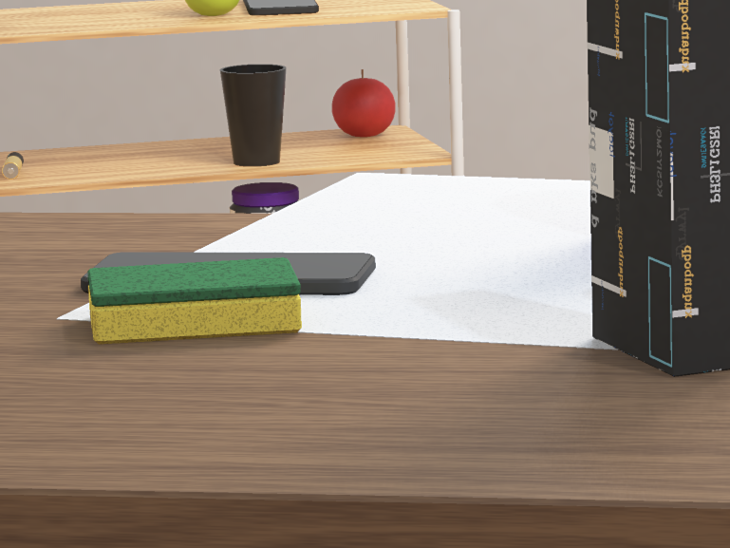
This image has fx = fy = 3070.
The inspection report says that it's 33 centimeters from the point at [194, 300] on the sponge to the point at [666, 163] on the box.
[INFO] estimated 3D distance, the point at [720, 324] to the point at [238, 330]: 32 centimeters
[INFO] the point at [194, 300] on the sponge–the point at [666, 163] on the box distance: 33 centimeters
